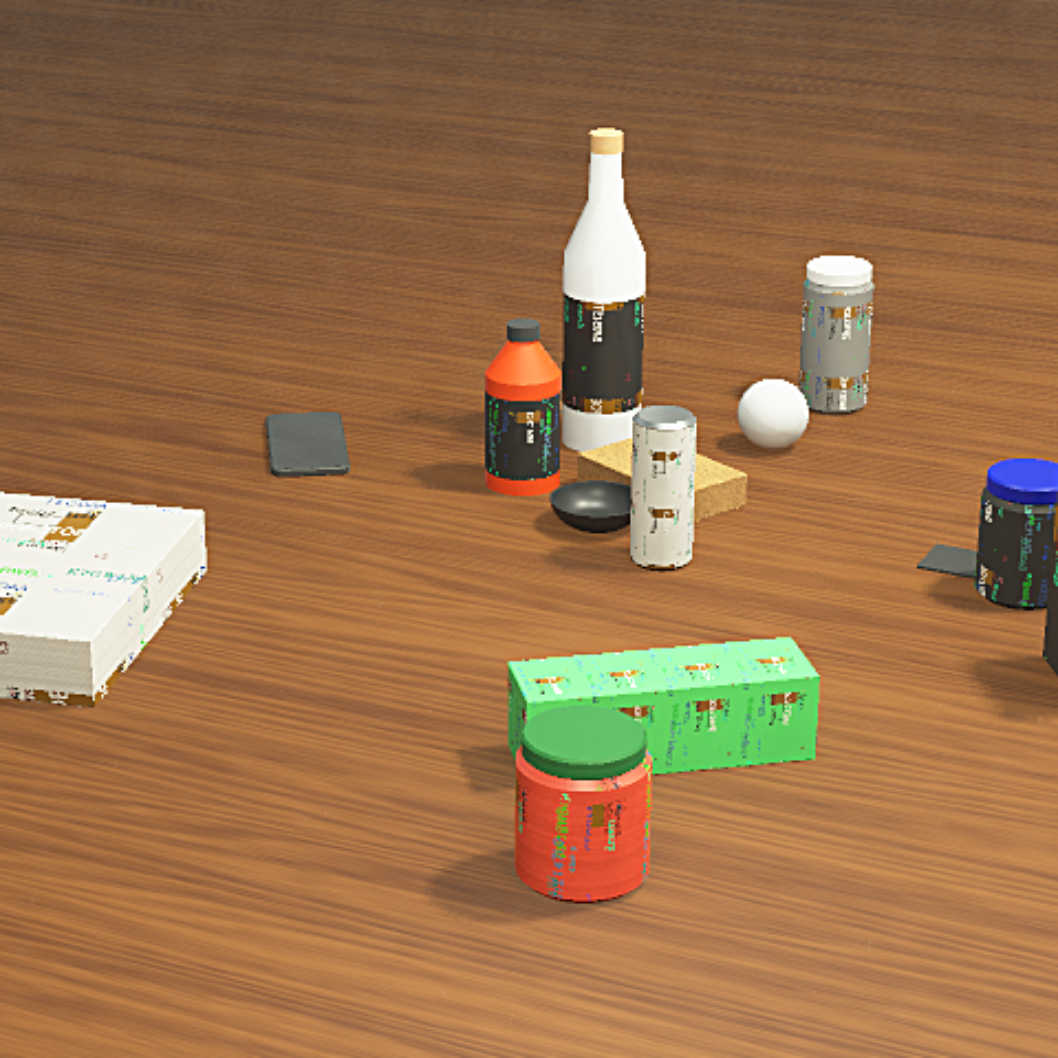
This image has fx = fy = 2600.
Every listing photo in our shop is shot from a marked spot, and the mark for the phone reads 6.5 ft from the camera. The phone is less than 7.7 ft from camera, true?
Yes.
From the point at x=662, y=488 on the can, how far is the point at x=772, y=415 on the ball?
0.8 ft
